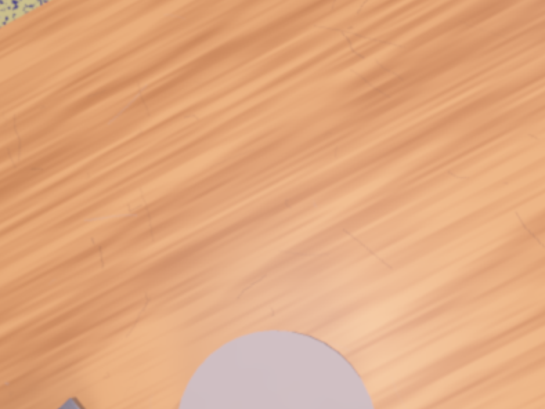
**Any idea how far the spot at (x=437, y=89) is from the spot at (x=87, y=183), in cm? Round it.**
~11 centimetres

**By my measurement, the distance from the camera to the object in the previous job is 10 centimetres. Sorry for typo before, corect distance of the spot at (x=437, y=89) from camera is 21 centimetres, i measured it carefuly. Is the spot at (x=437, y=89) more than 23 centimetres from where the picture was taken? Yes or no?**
No

